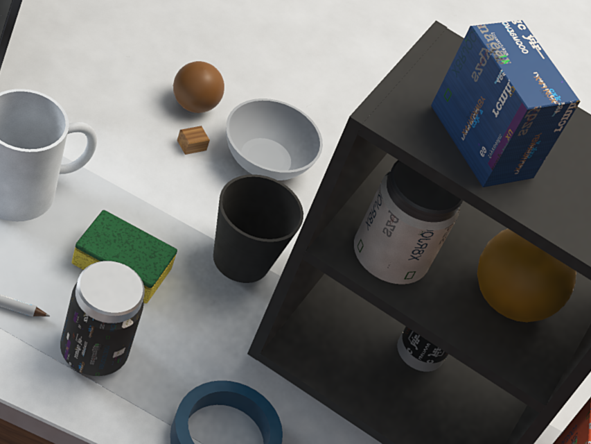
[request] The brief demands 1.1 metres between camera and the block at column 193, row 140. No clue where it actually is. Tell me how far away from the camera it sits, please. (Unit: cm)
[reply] Roughly 140.2 cm
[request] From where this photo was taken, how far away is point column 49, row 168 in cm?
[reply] Roughly 125.3 cm
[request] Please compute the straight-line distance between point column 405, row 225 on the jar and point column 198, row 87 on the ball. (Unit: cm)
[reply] Roughly 41.5 cm
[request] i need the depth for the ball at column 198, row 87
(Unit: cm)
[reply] Roughly 141.5 cm
